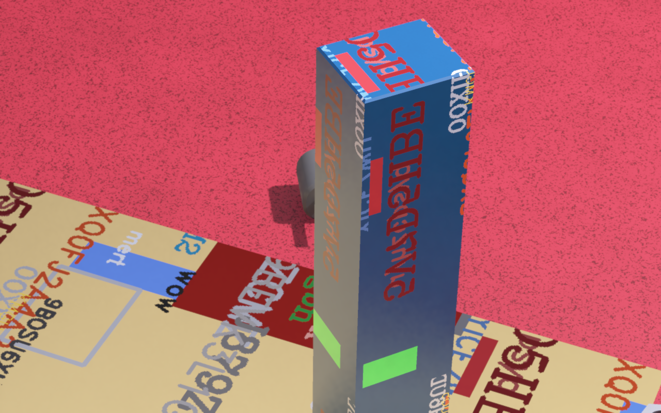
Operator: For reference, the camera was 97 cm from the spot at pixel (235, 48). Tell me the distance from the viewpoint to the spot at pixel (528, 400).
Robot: In camera coordinates, the spot at pixel (528, 400) has a depth of 77 cm.
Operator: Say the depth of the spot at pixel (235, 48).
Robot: The spot at pixel (235, 48) has a depth from the camera of 97 cm.
